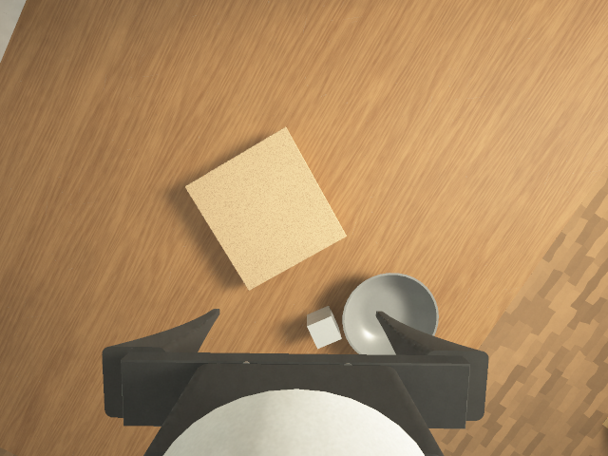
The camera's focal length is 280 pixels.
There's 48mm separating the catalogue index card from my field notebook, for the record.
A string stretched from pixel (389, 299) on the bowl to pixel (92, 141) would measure 490mm.
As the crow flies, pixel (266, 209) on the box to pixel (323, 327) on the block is 183mm.
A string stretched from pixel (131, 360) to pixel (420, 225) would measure 395mm.
